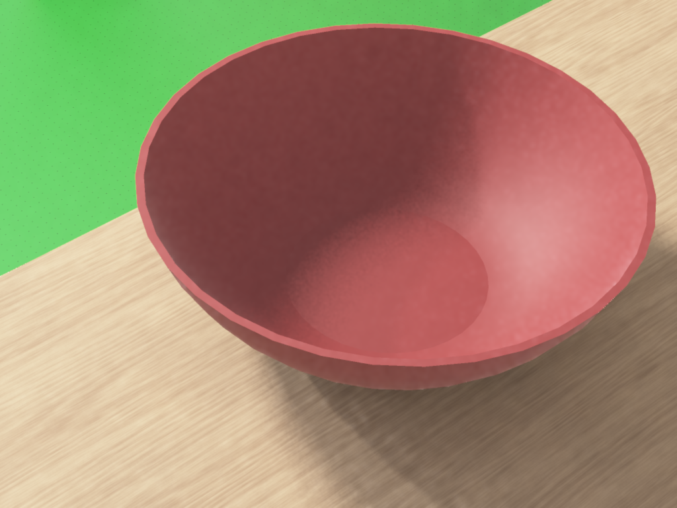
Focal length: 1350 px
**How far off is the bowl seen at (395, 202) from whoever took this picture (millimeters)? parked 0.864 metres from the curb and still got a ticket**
About 545 millimeters from the camera.

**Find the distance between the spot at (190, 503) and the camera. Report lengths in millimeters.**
Close to 442 millimeters.

